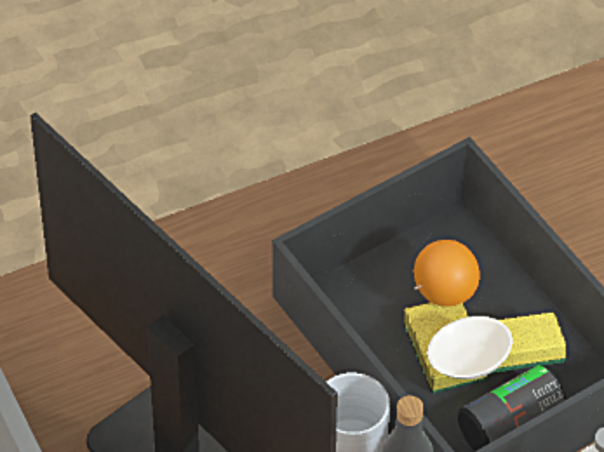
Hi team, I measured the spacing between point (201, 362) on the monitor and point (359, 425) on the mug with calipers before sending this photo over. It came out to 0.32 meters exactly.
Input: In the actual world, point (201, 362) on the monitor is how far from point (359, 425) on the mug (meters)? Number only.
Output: 0.32
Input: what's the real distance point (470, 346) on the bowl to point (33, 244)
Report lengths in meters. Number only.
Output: 1.35
